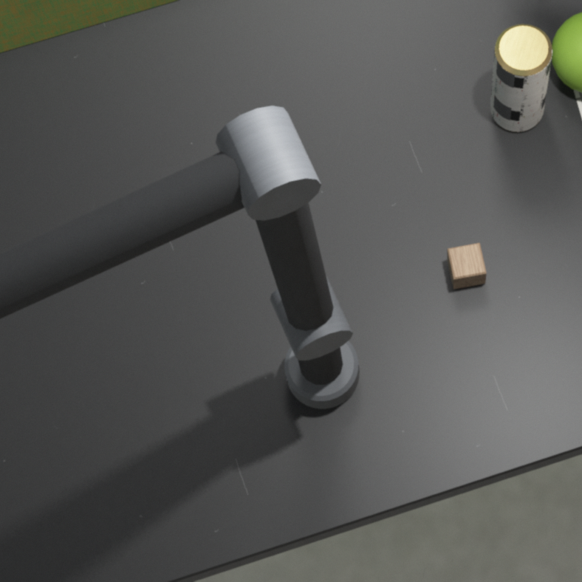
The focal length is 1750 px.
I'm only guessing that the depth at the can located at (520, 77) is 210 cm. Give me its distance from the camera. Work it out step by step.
Physical size ≈ 5.2 cm
Edge pixels: (492, 75), (547, 81)
Size in the image = √((547 - 492)² + (81 - 75)²) = 55 px
Depth = focal length · physical size / size in the image = 1750 · 5.2 / 55 = 165.5 cm
